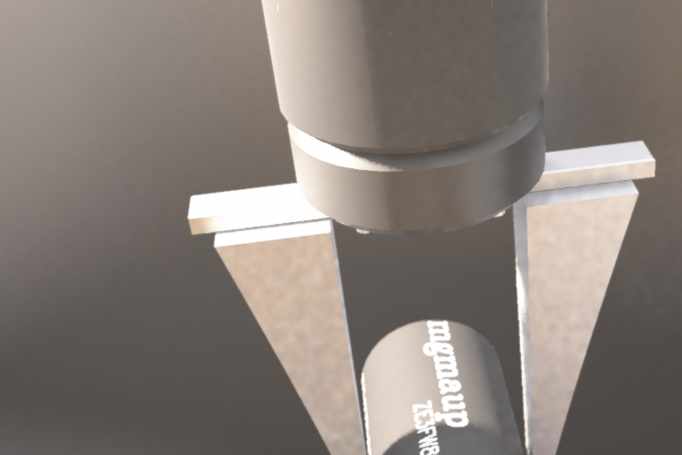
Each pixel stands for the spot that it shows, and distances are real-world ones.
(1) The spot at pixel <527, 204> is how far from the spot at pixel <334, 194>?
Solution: 2.2 inches.
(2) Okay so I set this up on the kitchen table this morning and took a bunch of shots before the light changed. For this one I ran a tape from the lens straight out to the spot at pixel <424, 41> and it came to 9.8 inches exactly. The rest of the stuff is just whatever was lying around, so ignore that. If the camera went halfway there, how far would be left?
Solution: 4.9 inches.
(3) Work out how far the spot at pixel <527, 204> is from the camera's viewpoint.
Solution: 11.8 inches.
